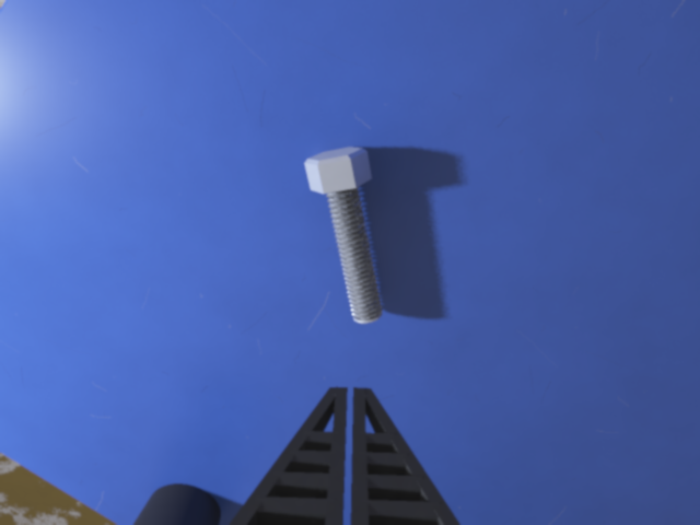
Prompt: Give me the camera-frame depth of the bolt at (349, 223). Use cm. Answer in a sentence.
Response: It's about 21 cm away.

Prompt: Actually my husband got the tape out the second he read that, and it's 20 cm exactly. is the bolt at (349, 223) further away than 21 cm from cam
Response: No

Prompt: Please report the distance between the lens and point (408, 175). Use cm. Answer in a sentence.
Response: It's 21 cm away.

